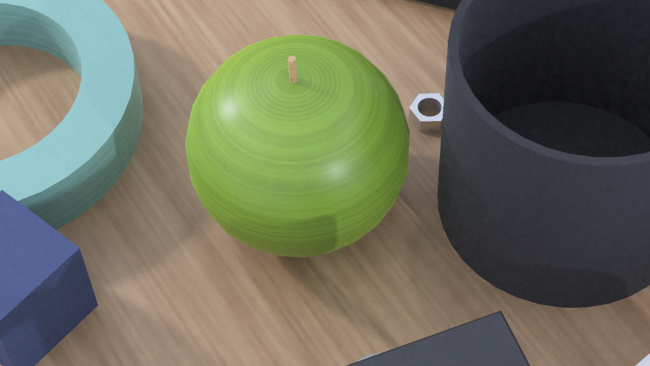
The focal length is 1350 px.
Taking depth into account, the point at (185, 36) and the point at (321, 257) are 115 millimetres apart.
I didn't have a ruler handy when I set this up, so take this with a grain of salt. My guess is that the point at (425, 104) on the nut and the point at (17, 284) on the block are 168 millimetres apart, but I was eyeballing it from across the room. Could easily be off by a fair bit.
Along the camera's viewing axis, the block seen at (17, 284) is 421 millimetres out.
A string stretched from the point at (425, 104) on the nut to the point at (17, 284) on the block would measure 165 millimetres.
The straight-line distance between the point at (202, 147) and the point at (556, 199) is 112 millimetres.
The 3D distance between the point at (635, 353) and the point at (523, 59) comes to 109 millimetres.
